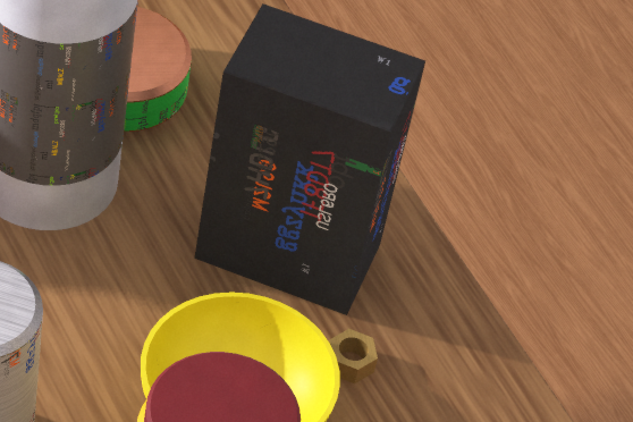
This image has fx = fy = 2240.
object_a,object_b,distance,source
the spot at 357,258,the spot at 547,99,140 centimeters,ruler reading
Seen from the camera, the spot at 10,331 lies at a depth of 104 centimeters.
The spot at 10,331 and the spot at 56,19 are 17 centimeters apart.
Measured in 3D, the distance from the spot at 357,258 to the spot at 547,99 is 140 centimeters.
